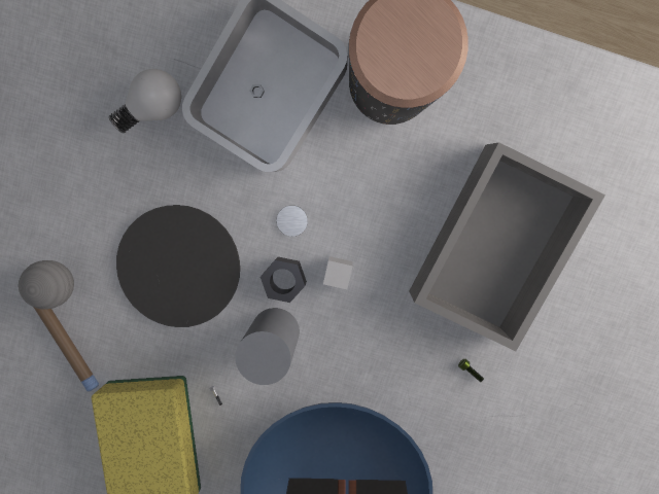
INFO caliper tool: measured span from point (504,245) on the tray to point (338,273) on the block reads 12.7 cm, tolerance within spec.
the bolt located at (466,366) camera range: 39.3 cm.
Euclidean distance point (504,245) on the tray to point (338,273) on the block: 12.7 cm.
